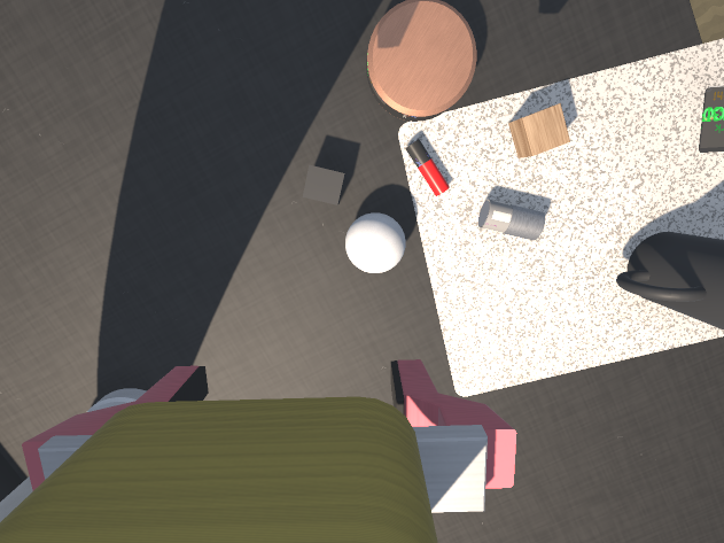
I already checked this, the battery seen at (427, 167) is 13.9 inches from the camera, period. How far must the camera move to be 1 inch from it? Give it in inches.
12.9 inches
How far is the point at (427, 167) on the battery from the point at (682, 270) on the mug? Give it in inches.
about 8.6 inches
